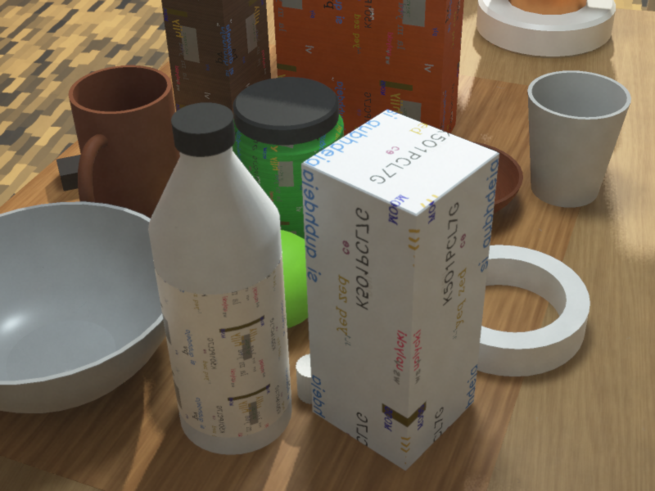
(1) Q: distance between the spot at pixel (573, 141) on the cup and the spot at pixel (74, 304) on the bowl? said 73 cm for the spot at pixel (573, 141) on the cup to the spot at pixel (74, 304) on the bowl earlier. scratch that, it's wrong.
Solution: 38 cm.
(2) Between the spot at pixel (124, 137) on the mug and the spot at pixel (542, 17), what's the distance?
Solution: 48 cm.
